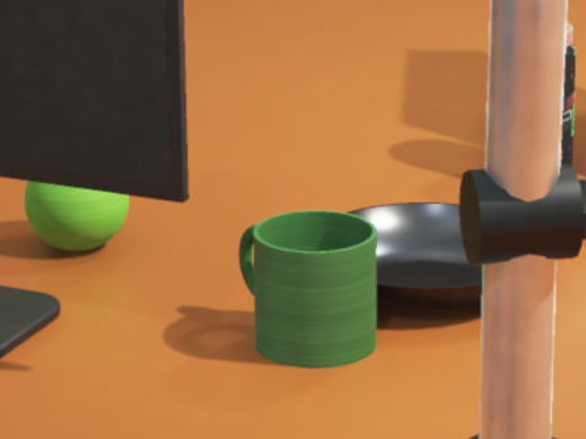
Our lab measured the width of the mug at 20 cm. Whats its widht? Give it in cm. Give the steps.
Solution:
True size = 20.0 cm (from the question)
So the width is 20.0 cm.
